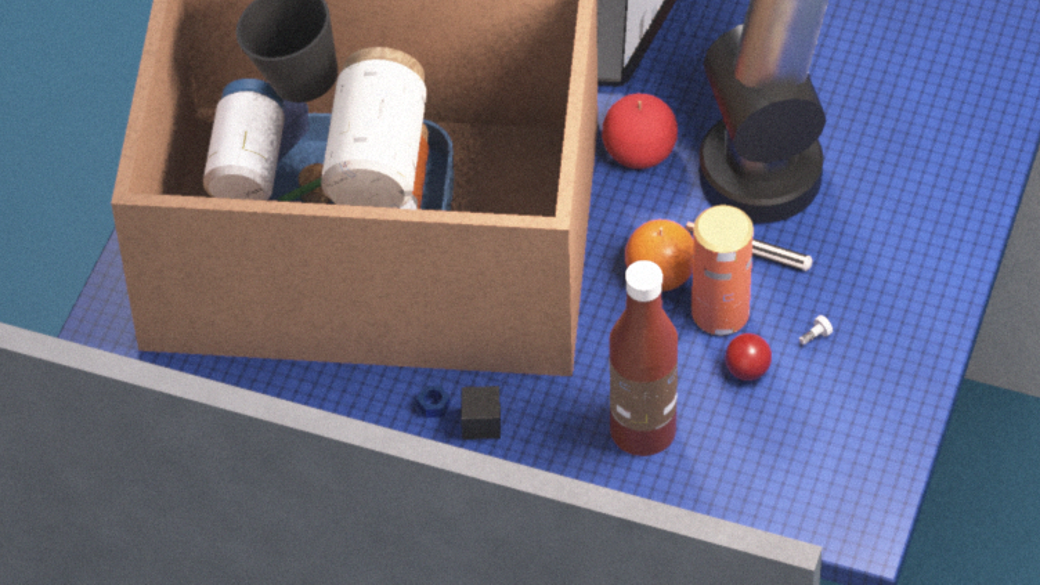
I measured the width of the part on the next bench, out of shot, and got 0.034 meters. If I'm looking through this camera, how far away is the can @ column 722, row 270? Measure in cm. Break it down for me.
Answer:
True span ≈ 5.1 cm
Edges: (692, 269), (749, 270)
Span in the image = √((749 − 692)² + (270 − 269)²) = 57 px
Focal length ≈ 3560 px
Distance from the camera = focal length × true span / span in the image = 3560 × 5.1 / 57 = 318.5 cm
